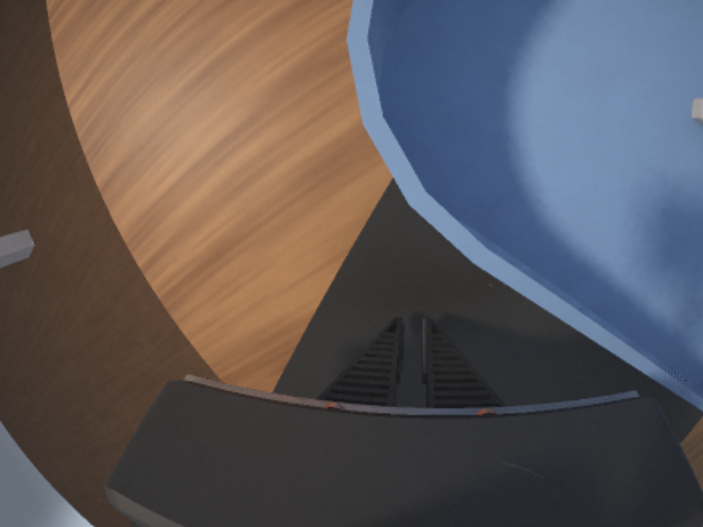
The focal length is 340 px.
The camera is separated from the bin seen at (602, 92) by 90 mm.
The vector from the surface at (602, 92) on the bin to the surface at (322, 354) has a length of 151 mm.
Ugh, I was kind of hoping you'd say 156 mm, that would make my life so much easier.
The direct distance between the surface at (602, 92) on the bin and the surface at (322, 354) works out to 151 mm.
